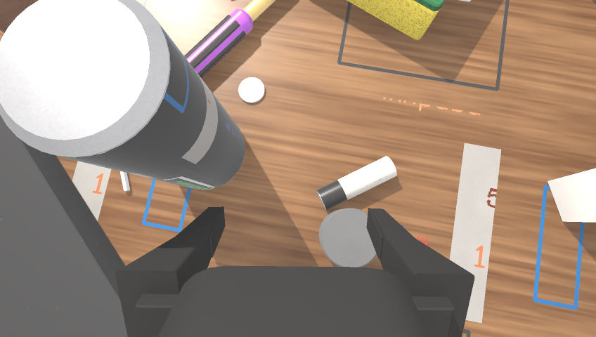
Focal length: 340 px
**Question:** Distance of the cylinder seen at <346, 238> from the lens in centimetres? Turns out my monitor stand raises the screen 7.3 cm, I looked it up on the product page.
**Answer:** The cylinder seen at <346, 238> sits 18.9 cm from the camera.

